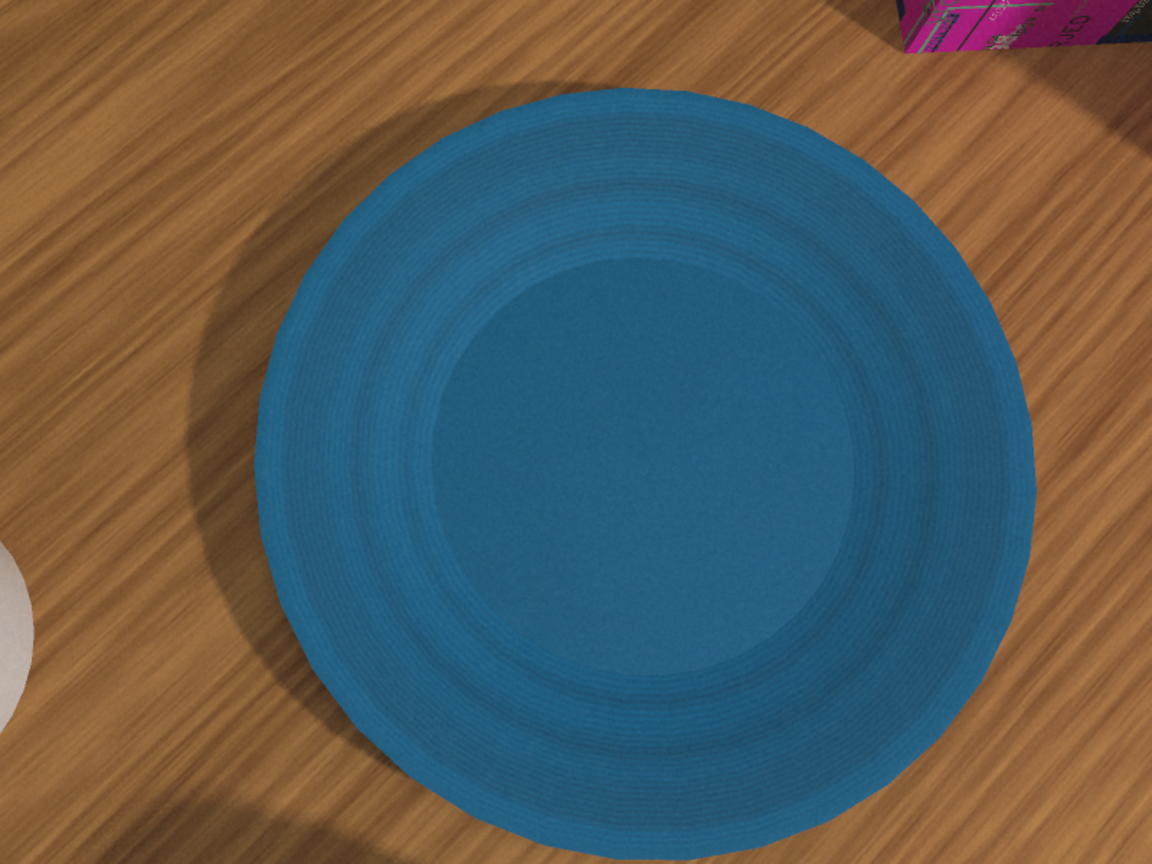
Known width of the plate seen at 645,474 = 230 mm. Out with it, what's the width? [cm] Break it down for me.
Real span ≈ 23.0 cm (as stated)
There's nothing to calculate: the width is 23.0 cm.
